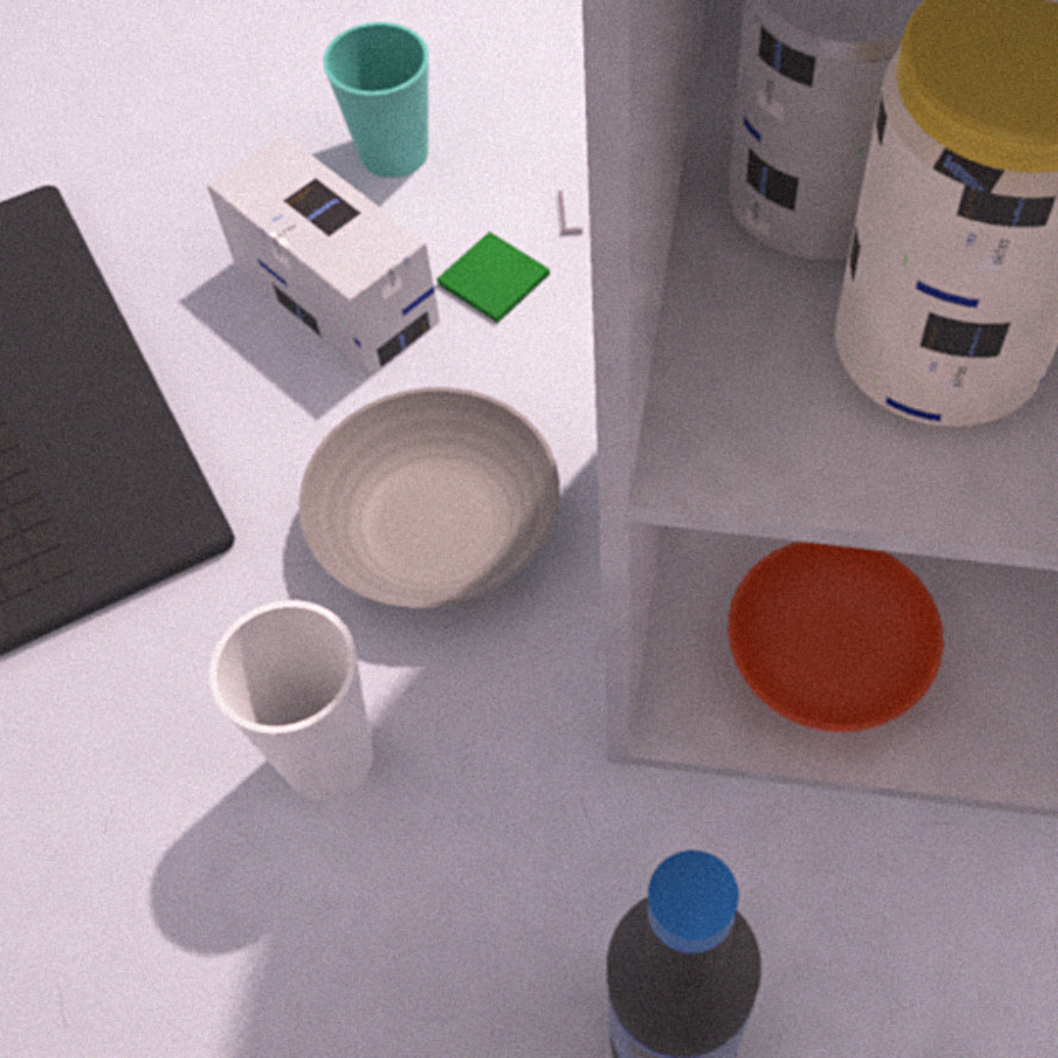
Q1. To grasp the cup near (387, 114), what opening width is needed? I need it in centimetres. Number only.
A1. 5.9

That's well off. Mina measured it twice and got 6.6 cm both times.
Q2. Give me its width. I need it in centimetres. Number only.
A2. 6.6

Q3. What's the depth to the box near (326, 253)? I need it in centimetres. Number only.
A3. 92.4

